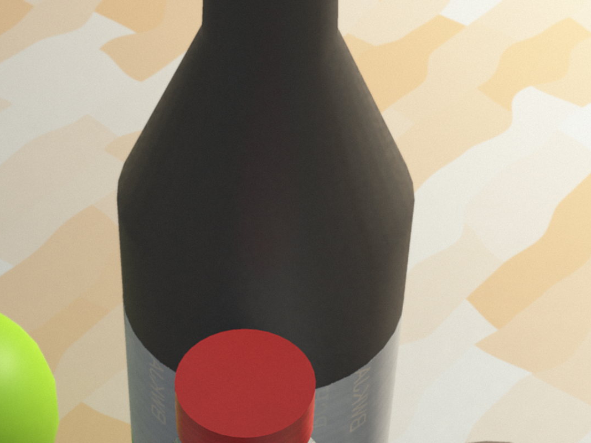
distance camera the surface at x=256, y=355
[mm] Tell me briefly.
Roughly 358 millimetres from the viewpoint.
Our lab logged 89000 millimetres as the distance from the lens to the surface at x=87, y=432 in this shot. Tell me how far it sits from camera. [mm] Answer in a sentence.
I think there's been a mix-up: it looks like 600 millimetres, not 89000 millimetres.
